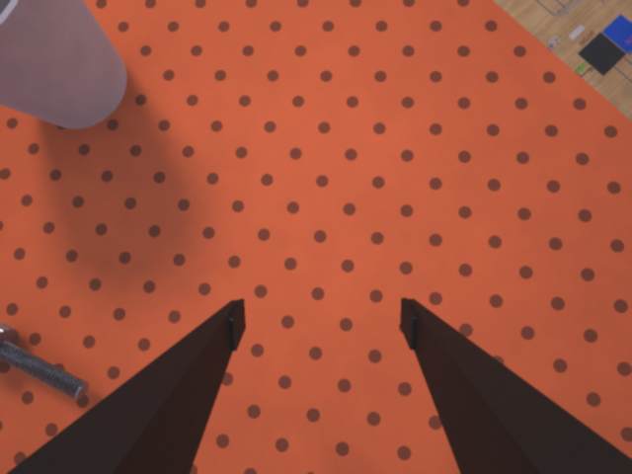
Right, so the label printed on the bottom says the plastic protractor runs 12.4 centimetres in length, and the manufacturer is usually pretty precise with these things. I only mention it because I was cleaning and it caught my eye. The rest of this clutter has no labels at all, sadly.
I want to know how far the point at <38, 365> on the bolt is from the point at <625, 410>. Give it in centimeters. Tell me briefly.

approx 32.6 centimeters

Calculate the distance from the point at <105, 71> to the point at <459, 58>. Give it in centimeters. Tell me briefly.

21.4 centimeters or so.

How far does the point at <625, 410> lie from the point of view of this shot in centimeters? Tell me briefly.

About 21 centimeters.

